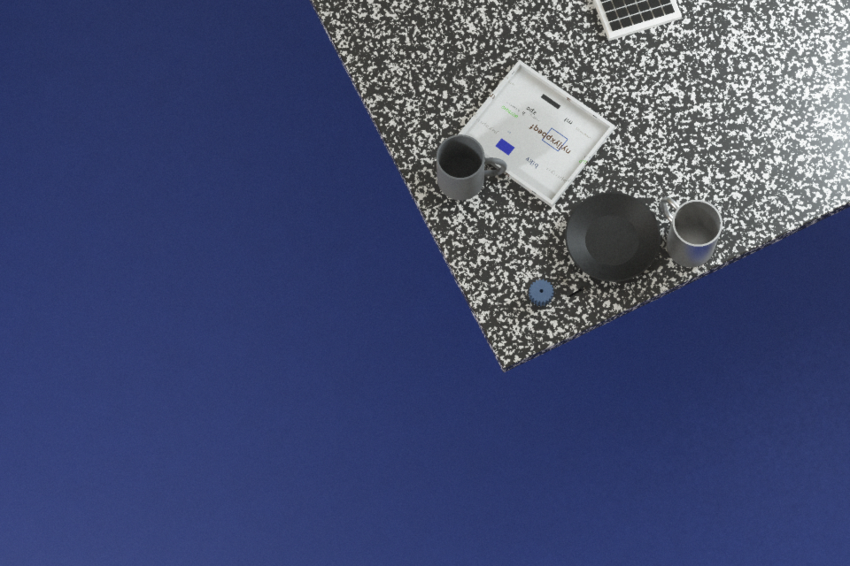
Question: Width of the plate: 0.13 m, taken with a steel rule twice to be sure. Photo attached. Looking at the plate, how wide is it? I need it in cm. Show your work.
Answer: Physical size ≈ 13.0 cm, as given
Answer: 13.0 cm
